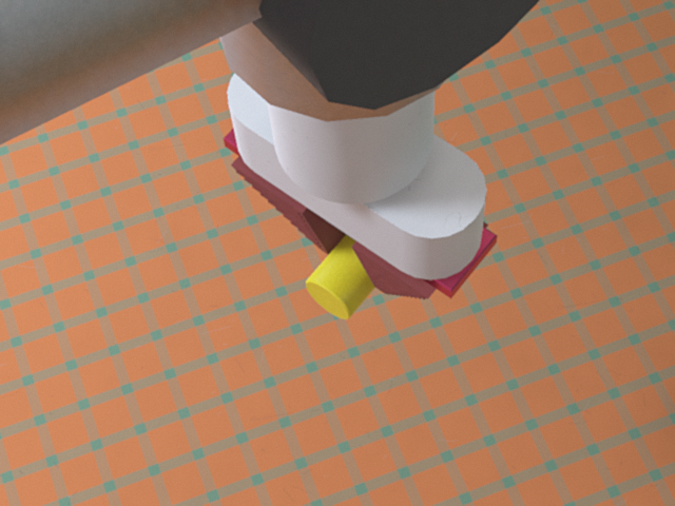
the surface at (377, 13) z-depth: 0.253 m
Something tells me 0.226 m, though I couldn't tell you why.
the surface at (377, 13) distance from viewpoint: 0.253 m
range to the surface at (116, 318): 0.649 m
